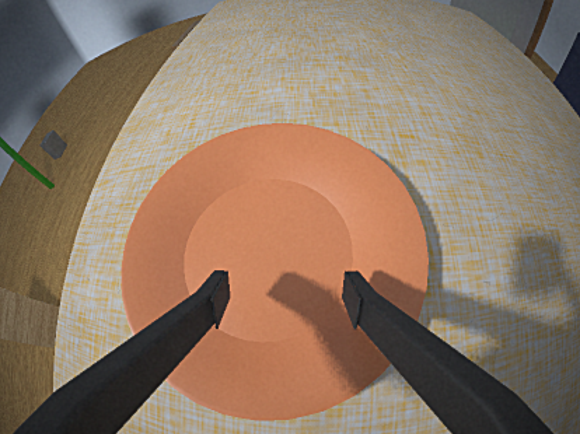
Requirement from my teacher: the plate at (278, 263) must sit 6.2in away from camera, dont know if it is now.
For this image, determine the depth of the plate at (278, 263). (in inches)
About 5.3in.
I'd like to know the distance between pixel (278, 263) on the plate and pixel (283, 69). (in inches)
I get 8.2in.
